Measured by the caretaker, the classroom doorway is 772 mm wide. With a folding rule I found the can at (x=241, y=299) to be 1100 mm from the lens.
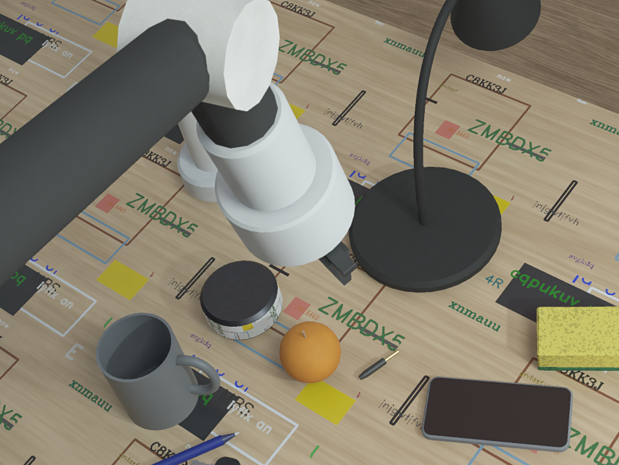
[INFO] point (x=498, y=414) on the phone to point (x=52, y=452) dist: 399 mm
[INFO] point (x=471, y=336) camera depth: 1069 mm
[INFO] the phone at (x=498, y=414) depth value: 1009 mm
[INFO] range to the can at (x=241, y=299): 1100 mm
